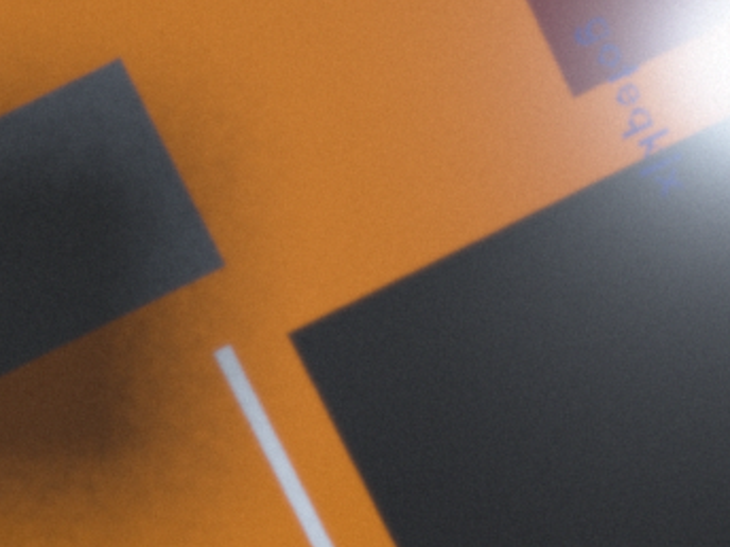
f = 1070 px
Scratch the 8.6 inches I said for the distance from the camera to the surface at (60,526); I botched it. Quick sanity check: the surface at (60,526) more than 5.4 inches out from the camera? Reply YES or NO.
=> NO.
